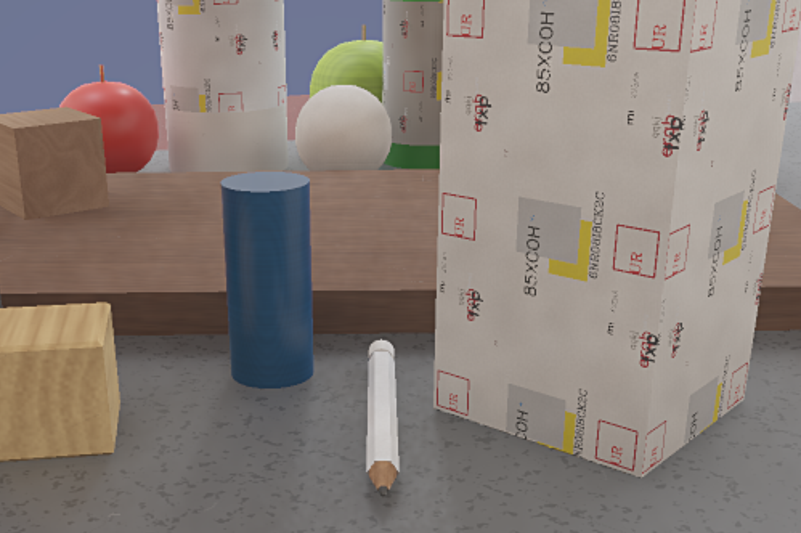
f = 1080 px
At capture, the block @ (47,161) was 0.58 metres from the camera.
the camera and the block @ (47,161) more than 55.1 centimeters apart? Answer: Yes
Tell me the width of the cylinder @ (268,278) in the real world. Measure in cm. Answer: 3.2 centimeters wide.
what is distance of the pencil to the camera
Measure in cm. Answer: The camera is 37.1 centimeters from the pencil.
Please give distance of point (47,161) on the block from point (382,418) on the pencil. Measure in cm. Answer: 29.8 centimeters
